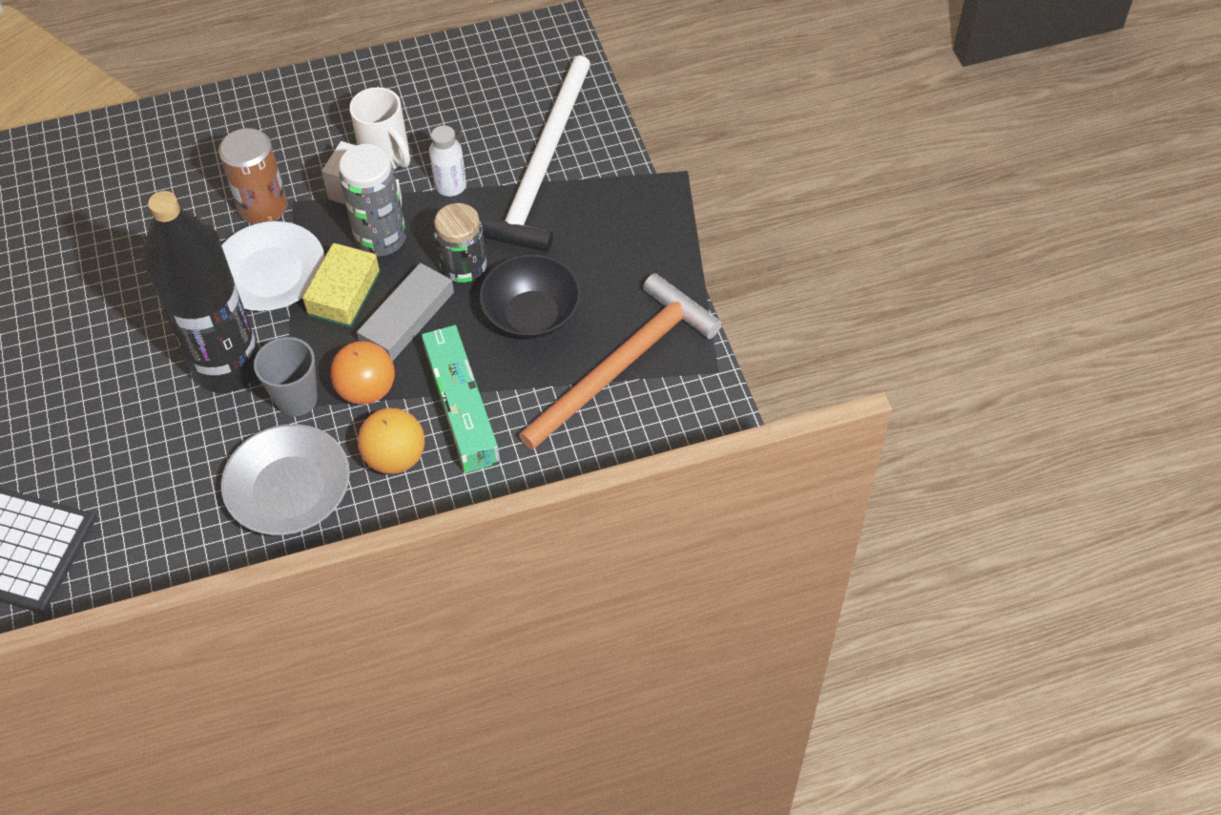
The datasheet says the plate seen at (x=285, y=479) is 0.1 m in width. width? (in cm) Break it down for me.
Actual size = 10.0 cm, as given
No estimate is needed, so the answer is 10.0 cm.
